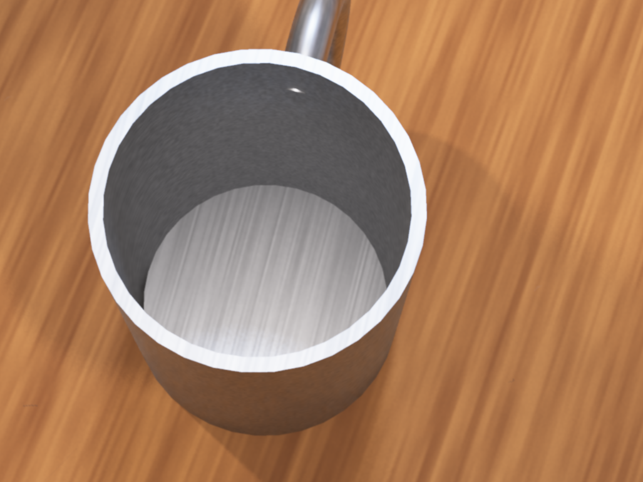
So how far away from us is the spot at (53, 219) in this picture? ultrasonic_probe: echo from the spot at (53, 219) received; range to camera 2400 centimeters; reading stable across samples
Roughly 38.4 centimeters. The 2400 centimeters figure must have the wrong number or unit.
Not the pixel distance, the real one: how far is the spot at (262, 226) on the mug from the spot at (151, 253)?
3.1 centimeters
